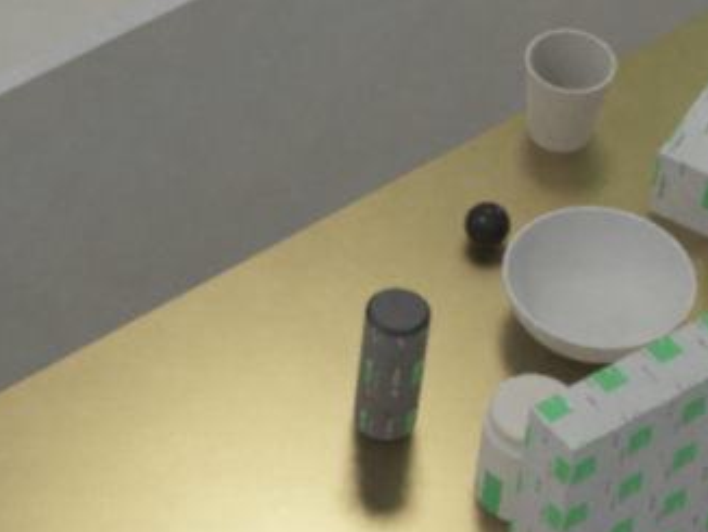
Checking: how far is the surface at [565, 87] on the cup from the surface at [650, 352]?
0.6 meters.
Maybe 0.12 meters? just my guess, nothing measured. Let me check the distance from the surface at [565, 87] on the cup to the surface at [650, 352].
0.6 meters.
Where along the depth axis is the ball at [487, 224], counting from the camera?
3.59 meters.
